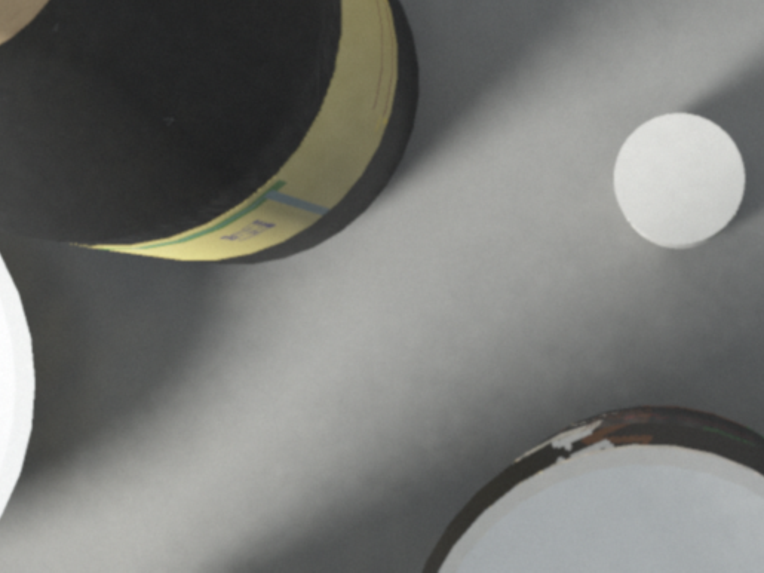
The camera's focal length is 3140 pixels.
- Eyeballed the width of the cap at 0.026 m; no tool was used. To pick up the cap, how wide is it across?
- 0.021 m.
